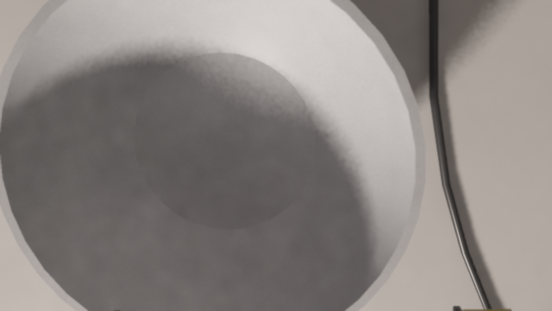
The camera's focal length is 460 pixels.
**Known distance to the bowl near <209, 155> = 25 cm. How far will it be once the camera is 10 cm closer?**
15 cm

